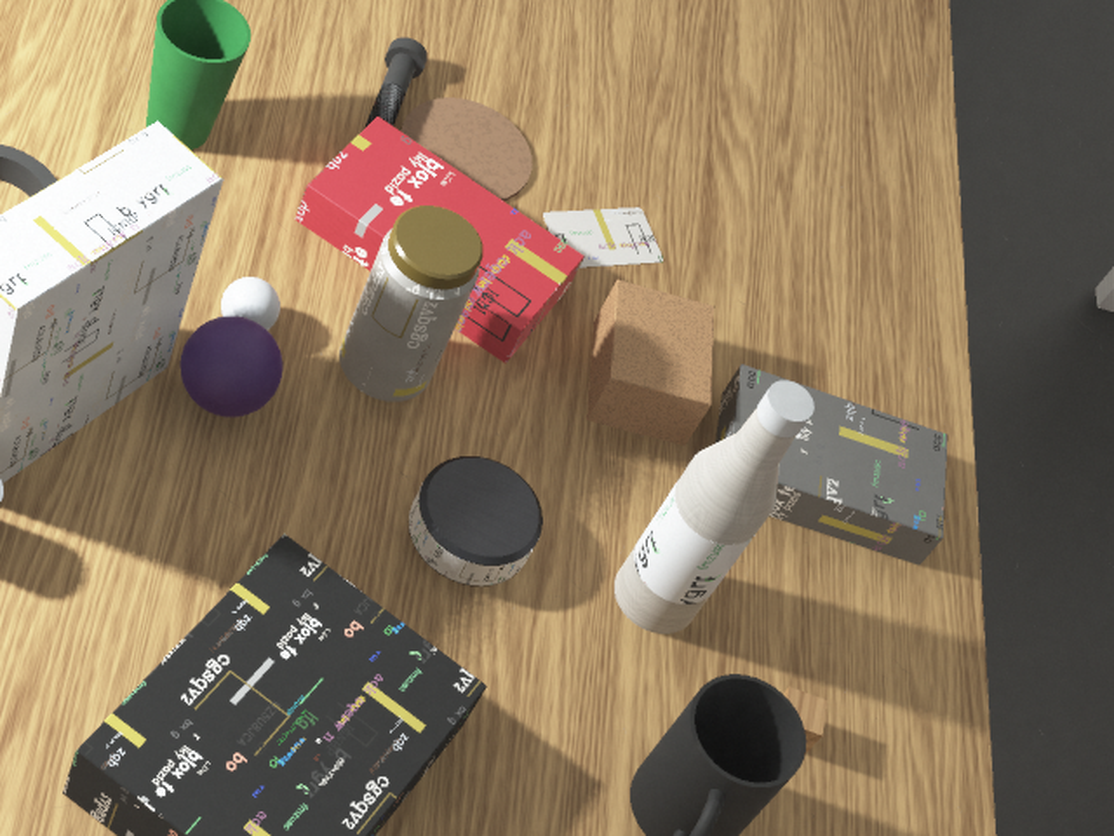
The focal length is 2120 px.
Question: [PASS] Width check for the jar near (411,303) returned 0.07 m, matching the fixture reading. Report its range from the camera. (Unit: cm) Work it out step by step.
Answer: True span = 7.0 cm (your figure)
Edges: (366, 284), (457, 323)
Apparent span = sqrt((457 - 366)^2 + (323 - 284)^2) = 99 px
Distance = focal length * true span / apparent span = 2120 * 7.0 / 99 = 149.9 cm
